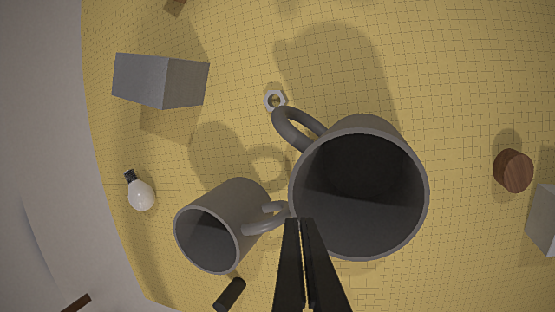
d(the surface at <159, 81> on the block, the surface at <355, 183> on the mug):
7.7 in
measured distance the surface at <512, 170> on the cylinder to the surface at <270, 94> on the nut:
8.9 in
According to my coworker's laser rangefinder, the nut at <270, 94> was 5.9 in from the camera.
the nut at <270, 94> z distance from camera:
5.9 in
